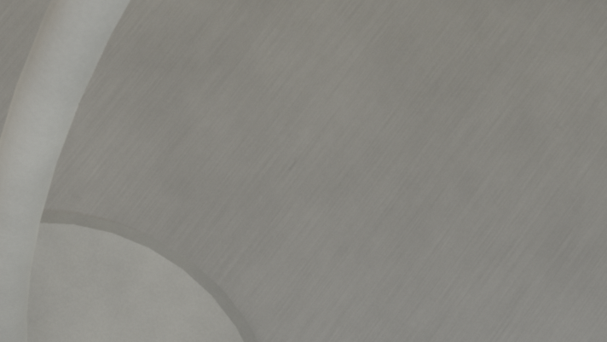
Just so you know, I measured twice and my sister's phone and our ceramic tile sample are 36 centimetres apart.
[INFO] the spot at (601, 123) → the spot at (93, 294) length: 20 centimetres.
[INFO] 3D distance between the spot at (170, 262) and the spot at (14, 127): 32 centimetres.
